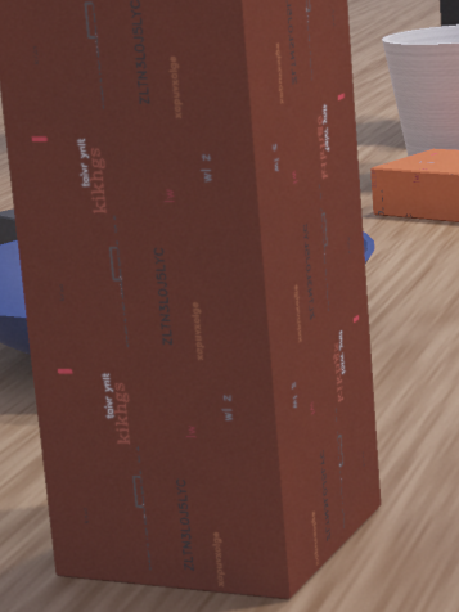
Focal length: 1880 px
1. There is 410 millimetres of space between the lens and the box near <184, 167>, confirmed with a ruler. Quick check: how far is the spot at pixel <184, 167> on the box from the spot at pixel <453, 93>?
467 millimetres.
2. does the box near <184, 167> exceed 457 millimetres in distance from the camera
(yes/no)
No.
